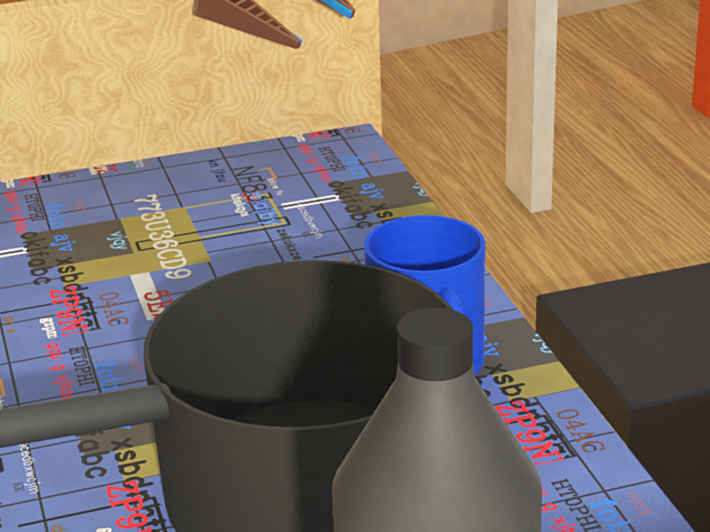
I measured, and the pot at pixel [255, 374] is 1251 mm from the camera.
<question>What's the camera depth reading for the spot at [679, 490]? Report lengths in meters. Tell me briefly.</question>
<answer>2.512 m from the camera.</answer>
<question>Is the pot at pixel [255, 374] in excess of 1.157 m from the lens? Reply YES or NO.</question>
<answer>YES</answer>
